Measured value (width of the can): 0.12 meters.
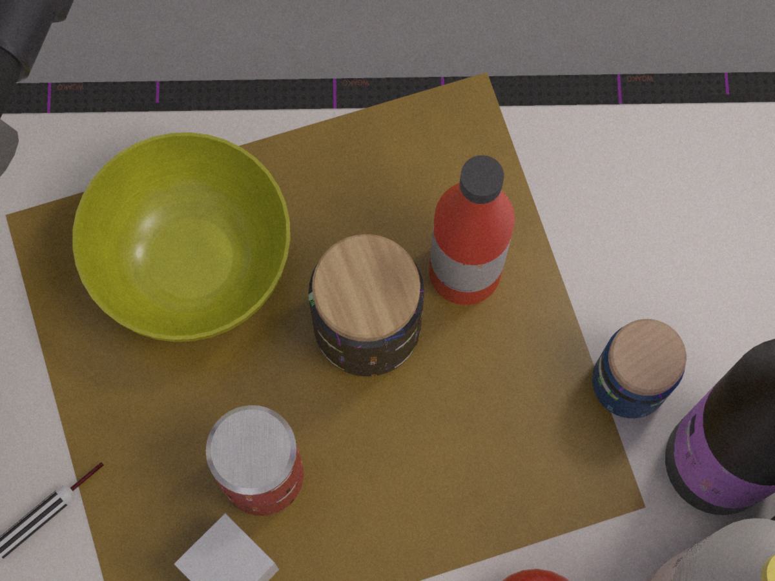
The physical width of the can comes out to 0.12 meters.
